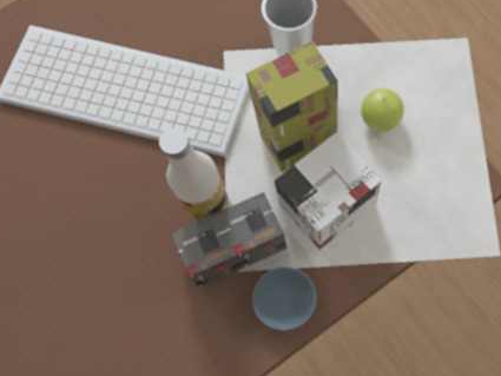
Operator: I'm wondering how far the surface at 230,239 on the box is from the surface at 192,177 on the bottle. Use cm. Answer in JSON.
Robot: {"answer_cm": 11.1}
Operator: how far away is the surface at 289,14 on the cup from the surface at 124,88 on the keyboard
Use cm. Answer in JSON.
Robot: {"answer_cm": 26.9}
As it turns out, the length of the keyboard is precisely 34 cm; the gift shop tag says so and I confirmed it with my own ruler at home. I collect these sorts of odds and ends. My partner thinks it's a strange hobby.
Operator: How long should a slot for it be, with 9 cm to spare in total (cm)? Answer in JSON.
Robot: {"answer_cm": 43}
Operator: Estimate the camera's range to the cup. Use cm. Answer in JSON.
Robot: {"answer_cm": 90.1}
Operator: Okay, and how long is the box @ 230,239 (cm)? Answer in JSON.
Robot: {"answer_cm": 12.3}
